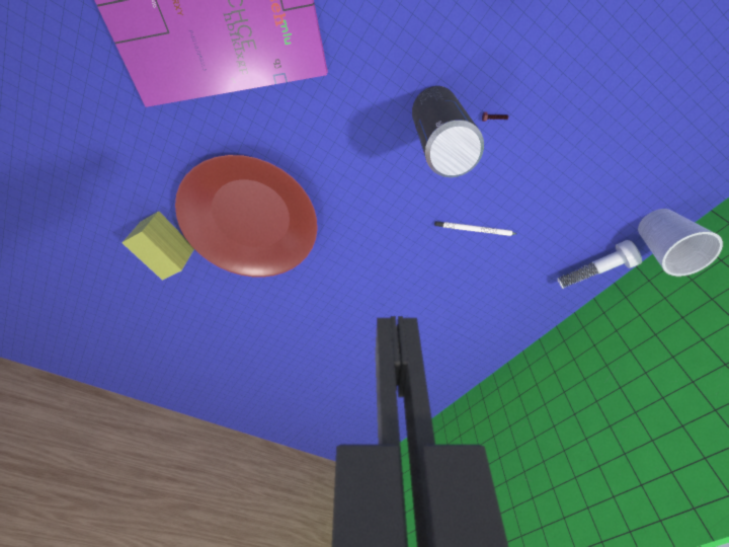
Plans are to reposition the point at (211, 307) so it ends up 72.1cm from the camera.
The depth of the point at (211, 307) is 65.3cm.
